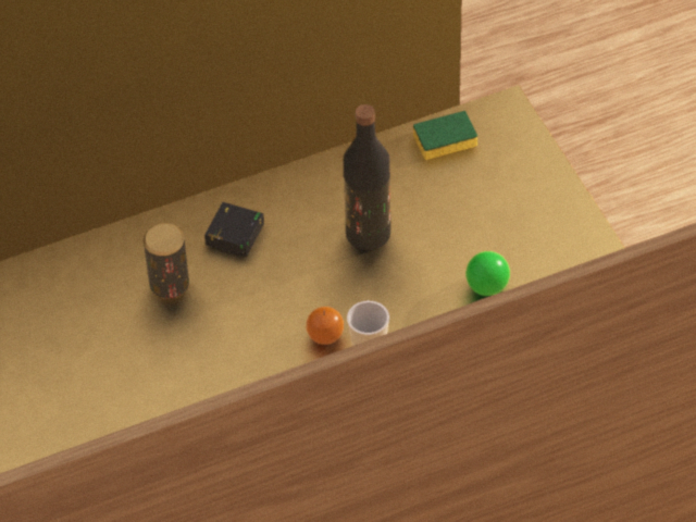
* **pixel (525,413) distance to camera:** 358 cm
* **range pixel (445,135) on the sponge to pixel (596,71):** 115 cm
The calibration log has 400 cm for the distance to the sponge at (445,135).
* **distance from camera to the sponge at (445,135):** 400 cm
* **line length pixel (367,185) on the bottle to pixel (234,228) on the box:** 25 cm
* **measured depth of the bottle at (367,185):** 377 cm
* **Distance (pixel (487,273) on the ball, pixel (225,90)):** 67 cm
